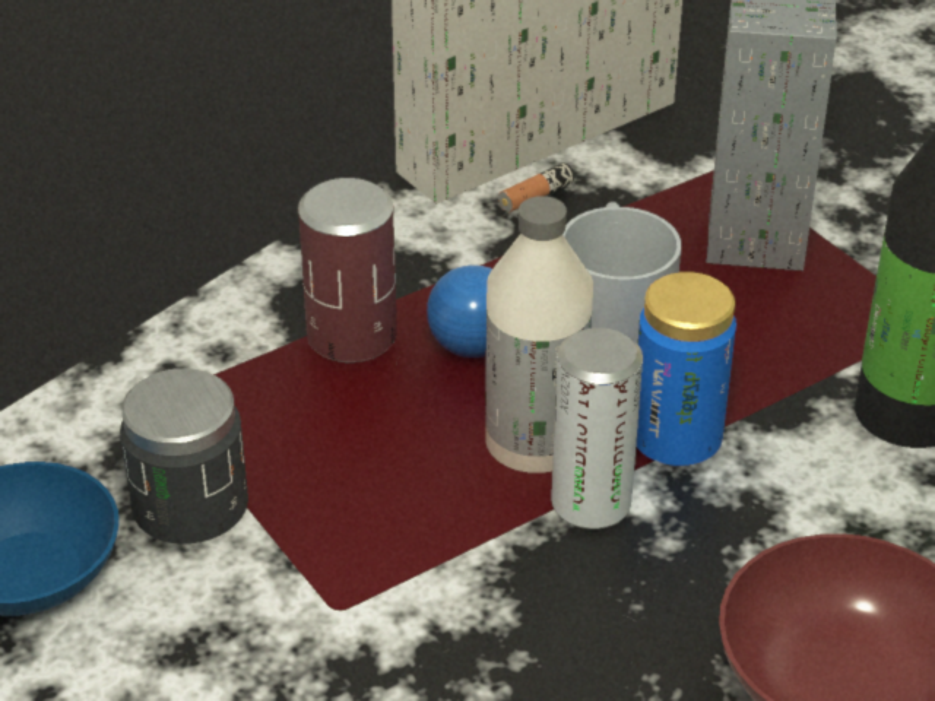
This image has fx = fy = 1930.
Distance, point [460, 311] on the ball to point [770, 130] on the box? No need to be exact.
The distance is about 1 ft.

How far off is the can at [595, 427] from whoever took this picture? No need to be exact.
I'd estimate 4 ft.

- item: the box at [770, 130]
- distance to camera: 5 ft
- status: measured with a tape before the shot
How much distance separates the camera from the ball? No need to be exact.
The camera is 5 ft from the ball.

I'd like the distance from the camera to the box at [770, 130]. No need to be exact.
5 ft.

